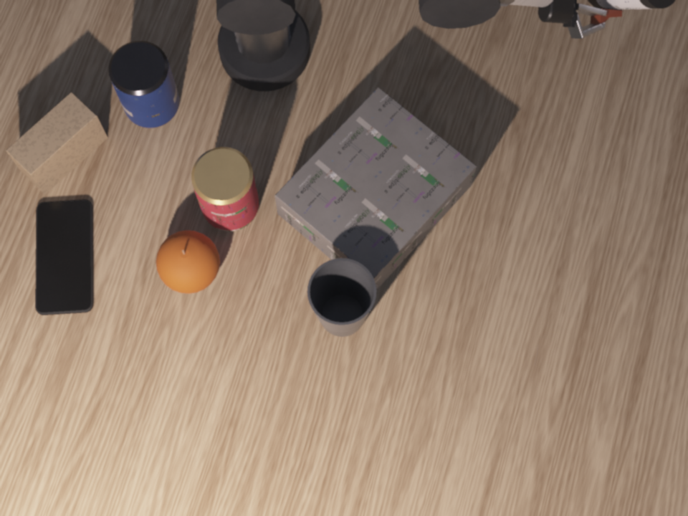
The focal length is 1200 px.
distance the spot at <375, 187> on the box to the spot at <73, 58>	0.46 m.
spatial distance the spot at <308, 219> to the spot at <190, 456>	0.32 m.
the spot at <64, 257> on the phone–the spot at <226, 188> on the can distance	0.24 m.
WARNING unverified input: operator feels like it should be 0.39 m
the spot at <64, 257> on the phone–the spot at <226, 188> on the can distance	0.24 m.
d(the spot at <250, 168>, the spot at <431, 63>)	0.32 m.
